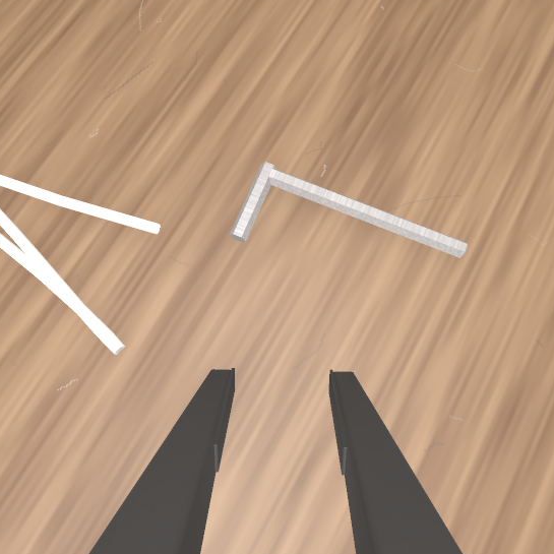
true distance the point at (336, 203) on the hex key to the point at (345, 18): 74 mm
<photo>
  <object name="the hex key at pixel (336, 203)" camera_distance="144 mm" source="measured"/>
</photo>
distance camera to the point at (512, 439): 133 mm
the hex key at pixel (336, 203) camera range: 144 mm
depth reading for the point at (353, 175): 151 mm
